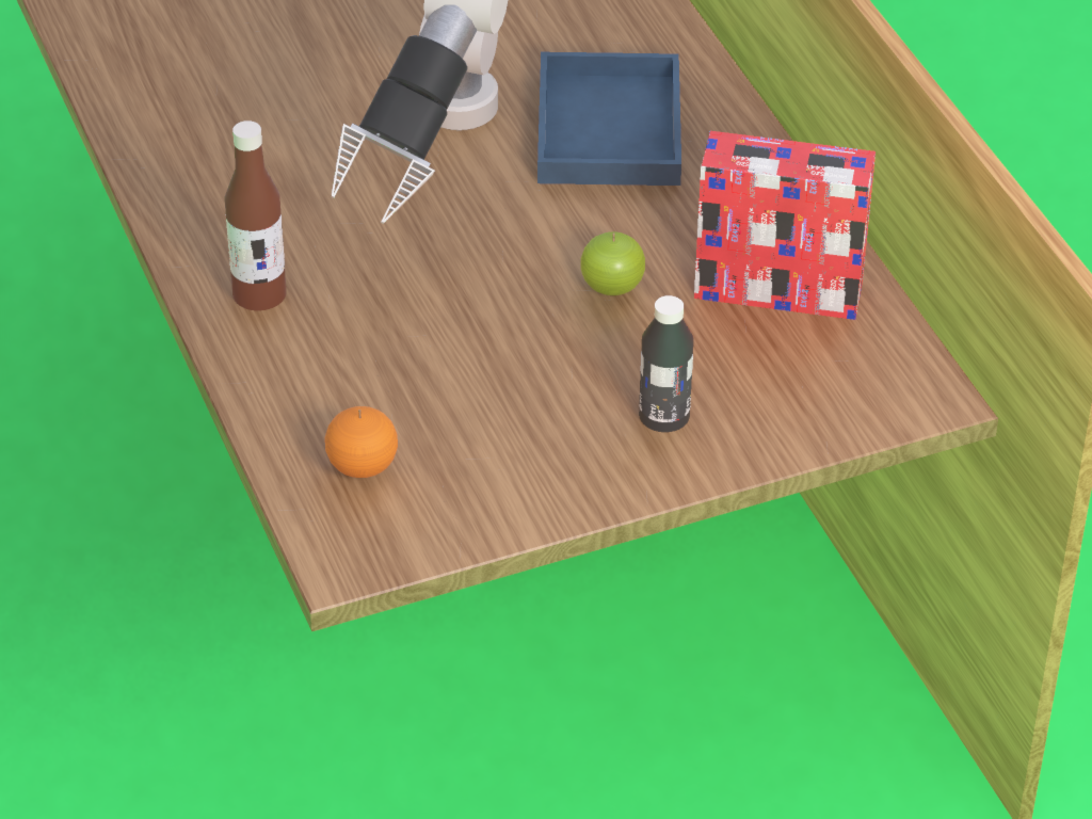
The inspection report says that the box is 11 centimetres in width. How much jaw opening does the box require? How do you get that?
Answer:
Physical size = 11.0 cm (as stated)
So the width is 11.0 cm.
